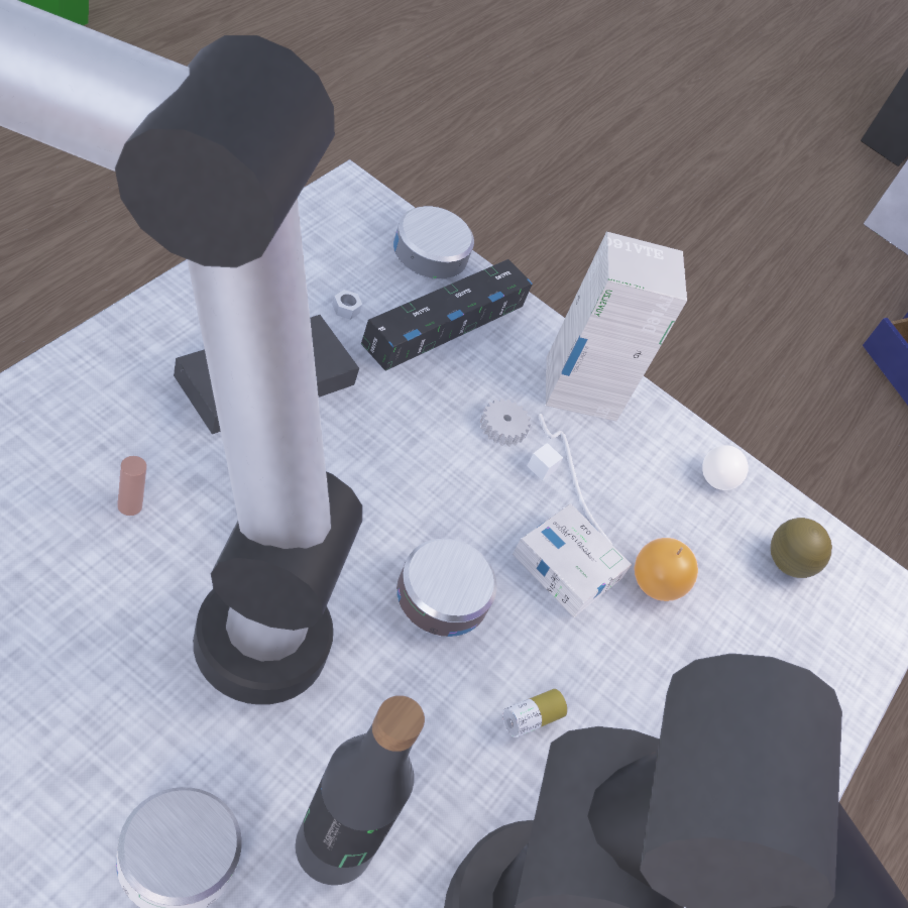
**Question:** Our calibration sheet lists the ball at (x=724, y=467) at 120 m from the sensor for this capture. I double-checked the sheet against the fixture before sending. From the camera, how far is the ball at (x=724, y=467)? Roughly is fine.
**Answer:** About 124 centimeters, going by the photo. Is 120 m a typo?

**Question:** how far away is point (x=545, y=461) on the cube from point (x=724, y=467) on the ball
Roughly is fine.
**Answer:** It comes to 19 centimeters.

